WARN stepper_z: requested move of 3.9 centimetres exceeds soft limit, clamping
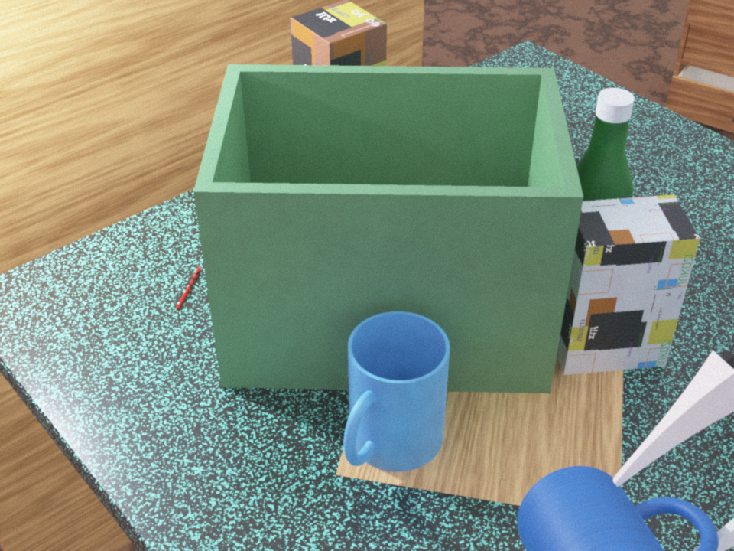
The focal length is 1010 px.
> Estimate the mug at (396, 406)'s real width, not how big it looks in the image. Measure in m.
0.078 meters
